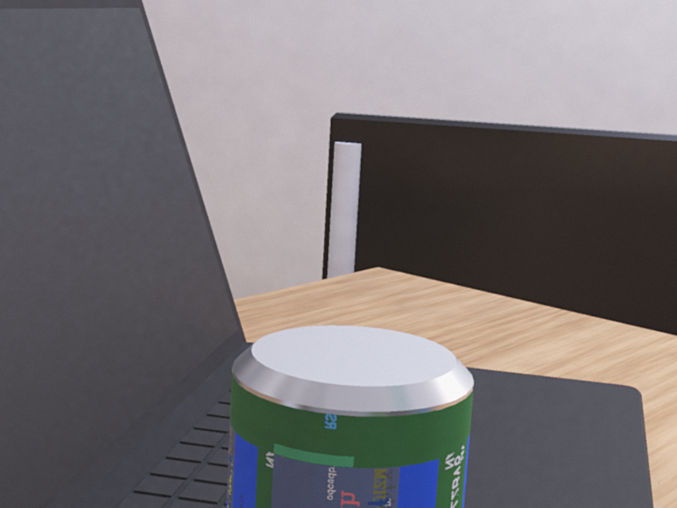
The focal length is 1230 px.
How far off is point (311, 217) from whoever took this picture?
238.2 centimetres

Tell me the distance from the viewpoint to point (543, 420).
60 centimetres

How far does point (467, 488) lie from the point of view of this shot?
51.1 centimetres

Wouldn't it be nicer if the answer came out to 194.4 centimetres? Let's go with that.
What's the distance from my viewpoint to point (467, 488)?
51.1 centimetres

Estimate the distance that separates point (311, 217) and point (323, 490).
213.8 centimetres

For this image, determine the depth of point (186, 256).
64.6 centimetres

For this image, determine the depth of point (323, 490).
24.8 centimetres

